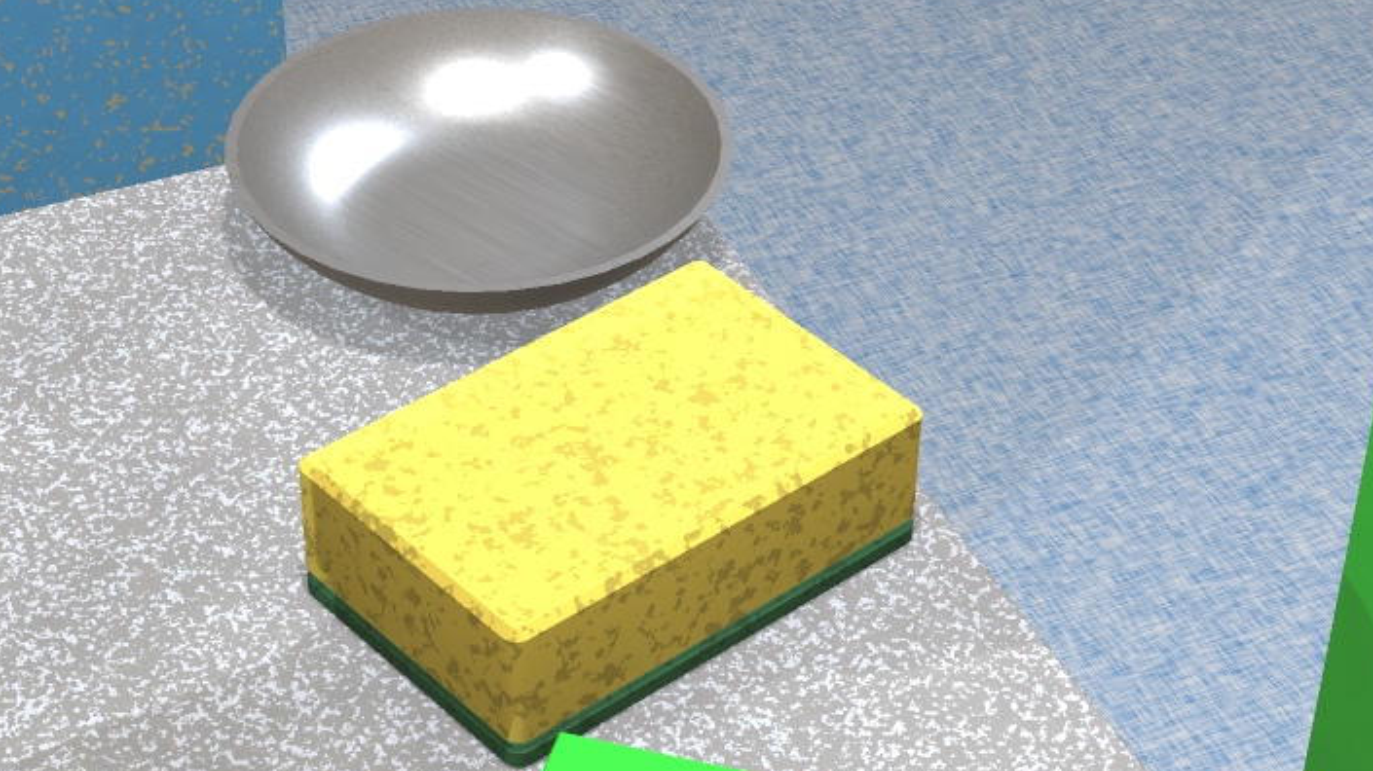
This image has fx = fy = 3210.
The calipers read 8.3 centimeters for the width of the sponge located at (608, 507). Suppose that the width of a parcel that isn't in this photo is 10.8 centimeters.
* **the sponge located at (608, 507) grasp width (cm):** 8.3
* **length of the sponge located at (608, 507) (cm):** 12.3
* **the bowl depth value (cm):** 83.4
